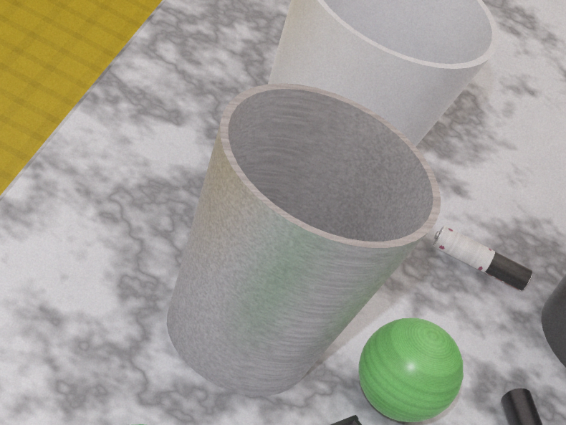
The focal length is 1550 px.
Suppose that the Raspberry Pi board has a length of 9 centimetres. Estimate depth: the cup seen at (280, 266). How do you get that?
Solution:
Real size ≈ 11.4 cm
Endpoints: (174, 345), (375, 113)
Apparent size = √((375 − 174)² + (345 − 113)²) = 307 px
Distance from the camera = focal length × real size ÷ apparent size = 1550 × 11.4 ÷ 307 = 57.6 cm
